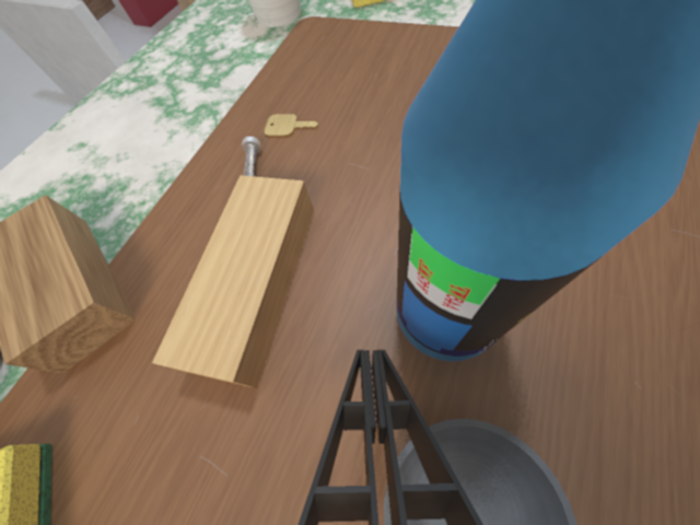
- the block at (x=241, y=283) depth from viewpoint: 182 millimeters
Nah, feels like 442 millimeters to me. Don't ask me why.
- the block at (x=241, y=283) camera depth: 182 millimeters
